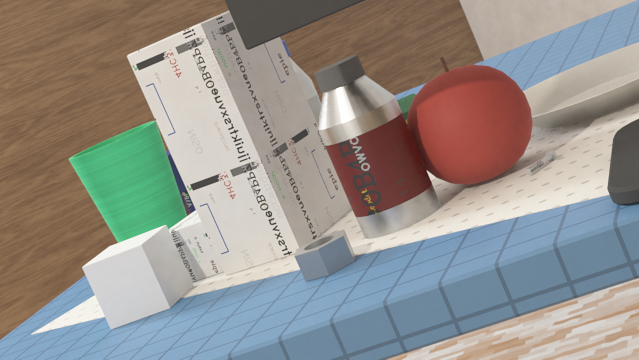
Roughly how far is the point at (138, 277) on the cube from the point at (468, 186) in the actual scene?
22.7 cm

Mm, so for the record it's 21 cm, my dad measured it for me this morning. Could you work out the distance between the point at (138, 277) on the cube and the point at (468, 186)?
21 cm

